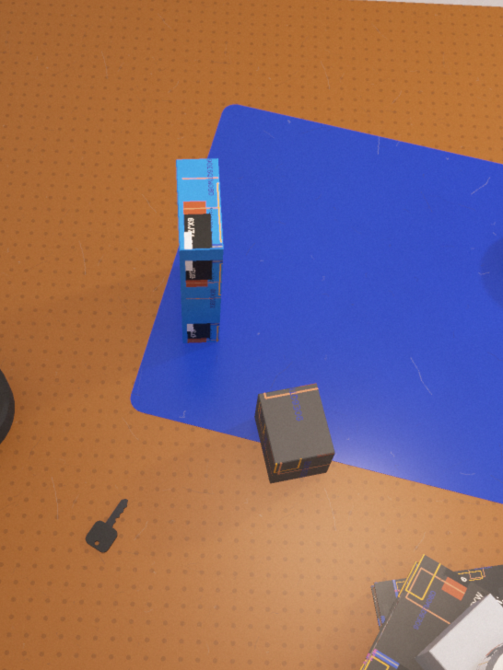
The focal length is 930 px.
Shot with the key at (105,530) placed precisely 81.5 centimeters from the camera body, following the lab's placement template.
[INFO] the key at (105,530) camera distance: 81.5 centimeters.
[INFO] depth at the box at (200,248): 73.6 centimeters.
